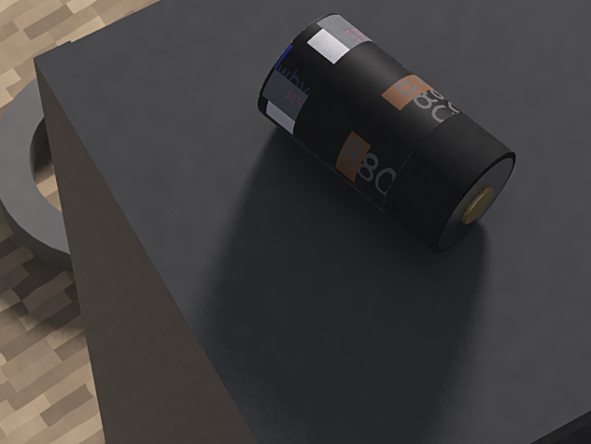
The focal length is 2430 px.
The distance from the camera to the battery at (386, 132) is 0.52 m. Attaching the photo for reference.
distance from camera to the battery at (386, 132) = 0.52 m
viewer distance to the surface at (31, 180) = 1.032 m
